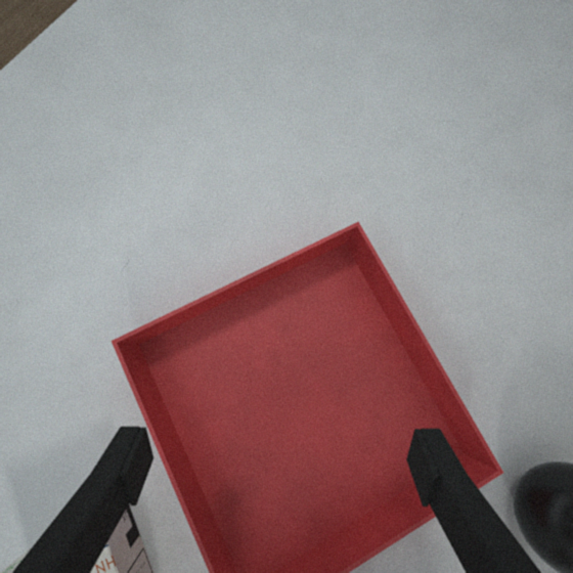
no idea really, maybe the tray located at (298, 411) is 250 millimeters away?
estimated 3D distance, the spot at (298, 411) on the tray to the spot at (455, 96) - 313 millimeters
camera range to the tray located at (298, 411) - 251 millimeters
